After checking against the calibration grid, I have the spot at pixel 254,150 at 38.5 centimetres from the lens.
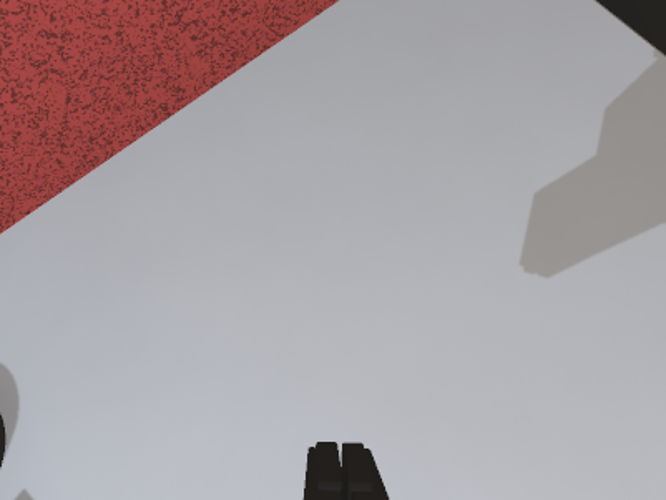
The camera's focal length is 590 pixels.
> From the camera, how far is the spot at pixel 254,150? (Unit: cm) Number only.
38.5
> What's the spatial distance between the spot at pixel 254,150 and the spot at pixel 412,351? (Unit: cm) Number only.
16.7
